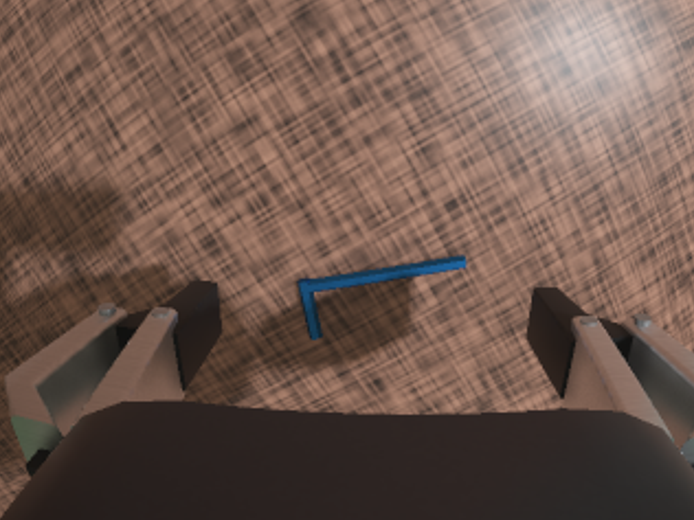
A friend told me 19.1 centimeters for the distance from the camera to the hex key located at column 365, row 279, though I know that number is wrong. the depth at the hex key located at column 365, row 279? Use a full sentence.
The camera sees the hex key located at column 365, row 279 at a depth of 19.6 centimeters.

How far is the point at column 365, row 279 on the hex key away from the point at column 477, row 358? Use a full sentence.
From the point at column 365, row 279 on the hex key to the point at column 477, row 358 it is 6.4 centimeters.

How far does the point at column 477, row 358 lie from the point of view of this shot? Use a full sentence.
The point at column 477, row 358 has a depth from the camera of 21.2 centimeters.

